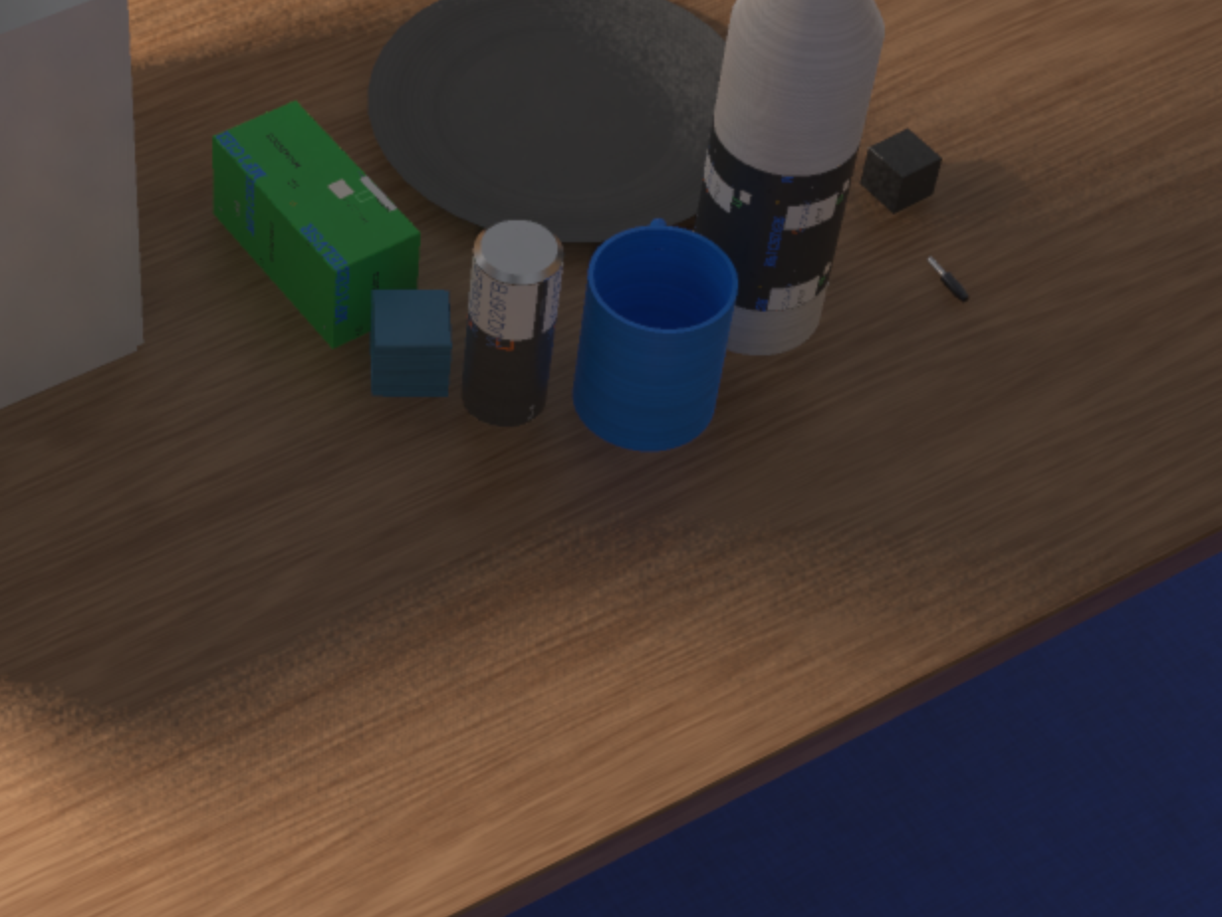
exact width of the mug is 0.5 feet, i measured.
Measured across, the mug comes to 0.5 feet.
